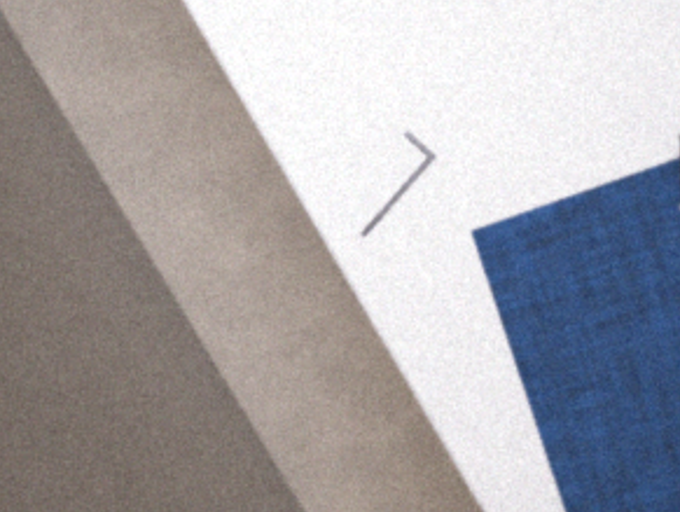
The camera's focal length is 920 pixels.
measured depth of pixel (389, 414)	1.25 m
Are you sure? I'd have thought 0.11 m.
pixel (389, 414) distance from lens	1.25 m
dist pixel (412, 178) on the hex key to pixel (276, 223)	0.84 m
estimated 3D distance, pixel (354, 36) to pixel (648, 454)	0.23 m
